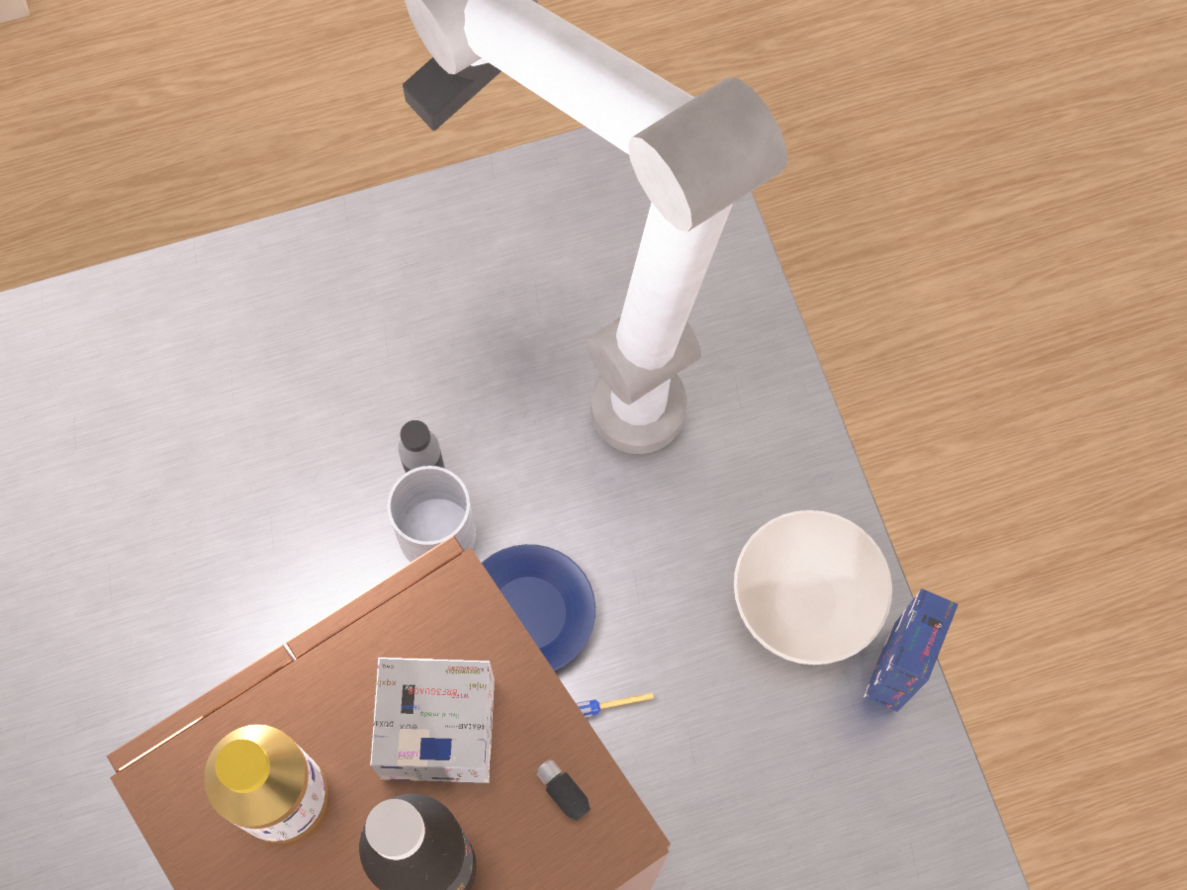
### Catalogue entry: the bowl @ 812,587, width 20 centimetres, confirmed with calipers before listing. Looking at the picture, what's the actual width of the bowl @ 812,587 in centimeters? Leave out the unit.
20

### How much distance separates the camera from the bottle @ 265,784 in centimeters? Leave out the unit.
122.7

